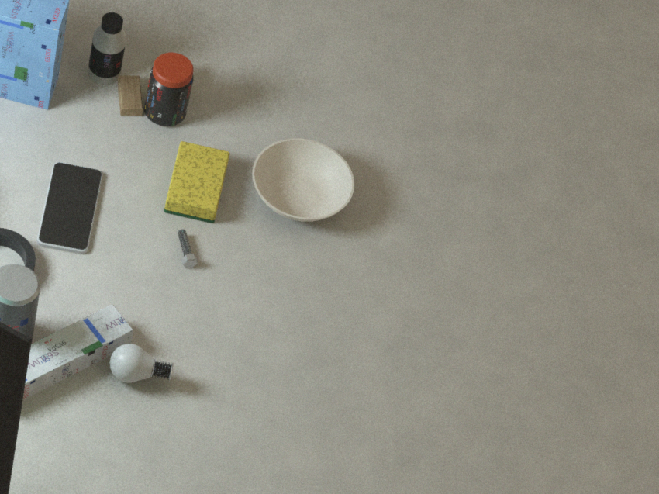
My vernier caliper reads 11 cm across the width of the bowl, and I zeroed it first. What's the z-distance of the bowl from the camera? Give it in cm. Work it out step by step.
Physical size ≈ 11.0 cm (from the question)
Opposite edges: (253, 180), (353, 180)
Size in the image = 353 − 253 = 100 px
Focal length ≈ 2680 px
Distance = focal length × physical size ÷ size in the image = 2680 × 11.0 ÷ 100 = 294.8 cm
